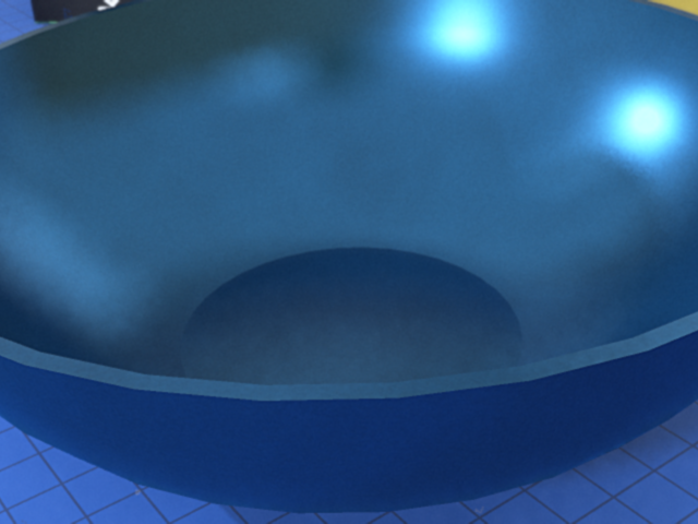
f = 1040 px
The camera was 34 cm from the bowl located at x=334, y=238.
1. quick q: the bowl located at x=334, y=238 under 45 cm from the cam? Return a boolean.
true
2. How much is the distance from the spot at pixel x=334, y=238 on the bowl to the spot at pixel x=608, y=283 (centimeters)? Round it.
9 cm
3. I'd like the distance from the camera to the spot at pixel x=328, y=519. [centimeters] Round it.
24 cm
